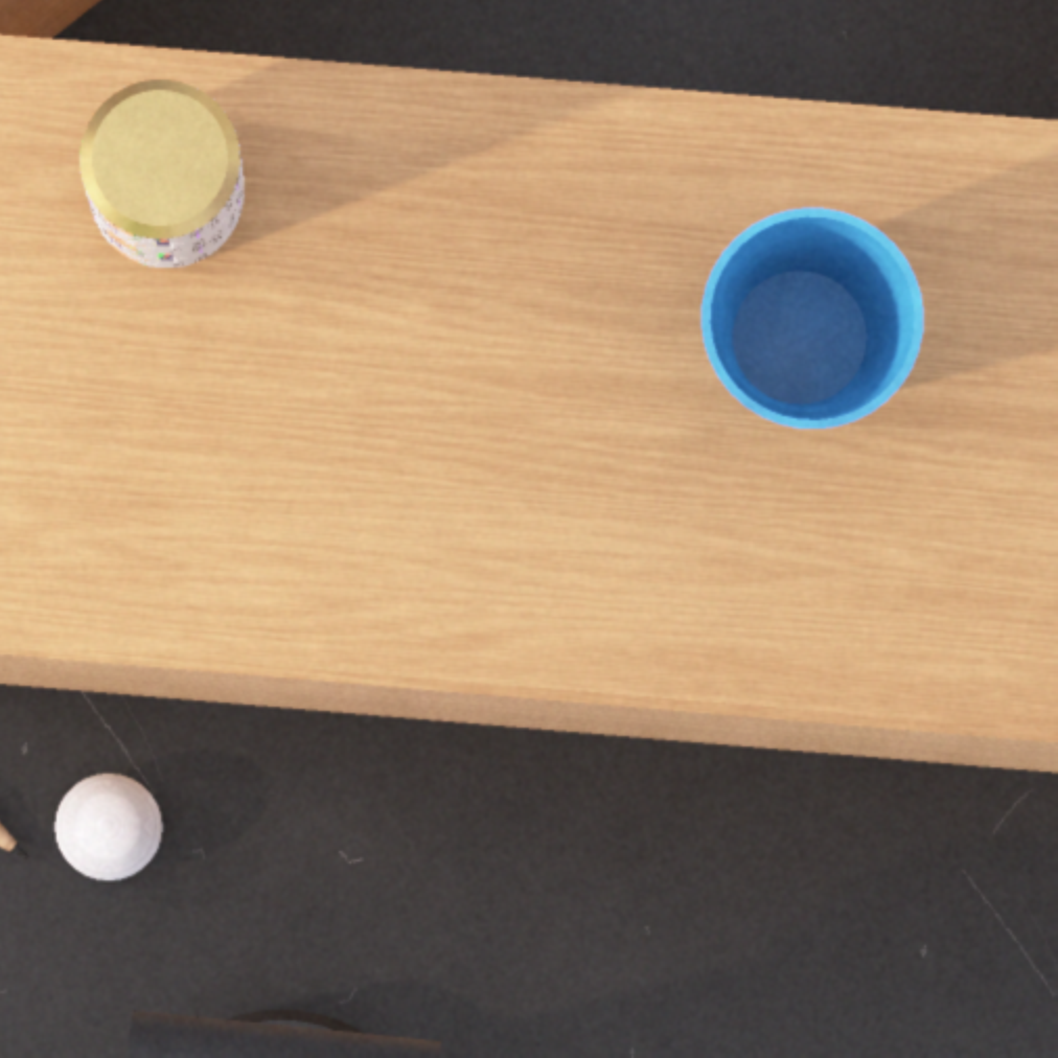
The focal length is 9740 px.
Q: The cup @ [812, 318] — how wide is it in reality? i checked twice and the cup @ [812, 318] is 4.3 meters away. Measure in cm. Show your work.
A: Depth ≈ 430.0 cm (from the question)
Edge pixels: (734, 239), (889, 395)
Size in the image = √((889 - 734)² + (395 - 239)²) = 220 px
Physical size = depth · size in the image / focal length = 430.0 · 220 / 9740 = 9.7 cm
